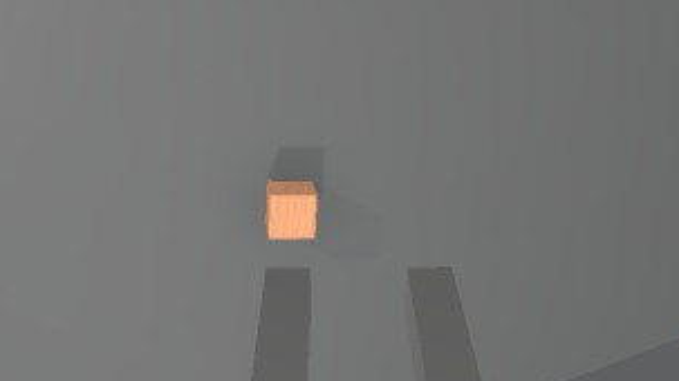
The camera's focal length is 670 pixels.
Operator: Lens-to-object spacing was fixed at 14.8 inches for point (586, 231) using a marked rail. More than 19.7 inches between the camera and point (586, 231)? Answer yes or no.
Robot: no
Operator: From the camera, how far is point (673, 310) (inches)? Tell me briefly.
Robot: The camera is 15.9 inches from point (673, 310).
